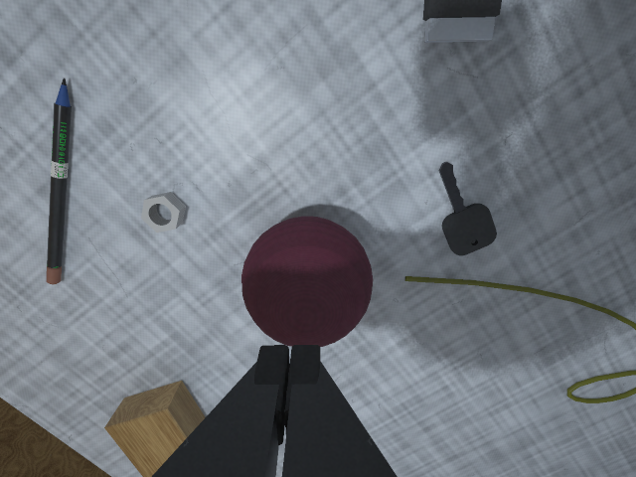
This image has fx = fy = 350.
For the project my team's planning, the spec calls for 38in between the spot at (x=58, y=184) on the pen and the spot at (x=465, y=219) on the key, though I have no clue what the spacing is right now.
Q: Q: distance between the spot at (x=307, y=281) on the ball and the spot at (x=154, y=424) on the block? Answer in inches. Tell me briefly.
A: approx 6.4in
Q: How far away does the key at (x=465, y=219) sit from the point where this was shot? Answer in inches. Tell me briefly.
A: I'd say 7.8in.
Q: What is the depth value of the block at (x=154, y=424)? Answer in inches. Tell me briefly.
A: Estimated at 8.8in.
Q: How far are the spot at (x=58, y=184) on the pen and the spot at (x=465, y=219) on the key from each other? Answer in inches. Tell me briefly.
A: Close to 8.9in.
